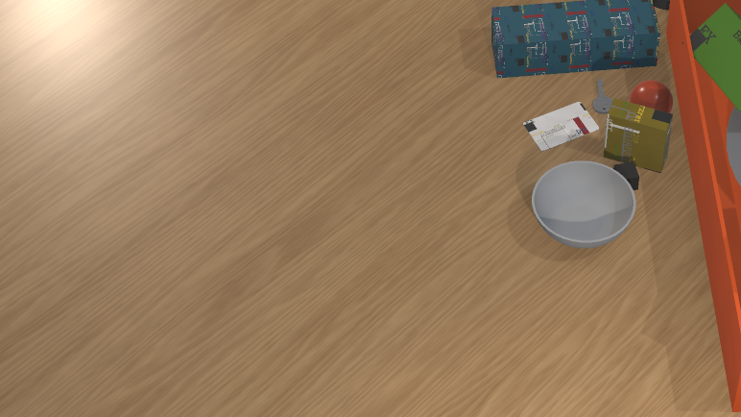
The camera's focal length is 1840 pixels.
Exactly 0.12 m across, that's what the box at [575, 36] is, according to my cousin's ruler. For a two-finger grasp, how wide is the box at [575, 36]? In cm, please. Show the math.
Real size = 12.0 cm (as stated)
So the width is 12.0 cm.
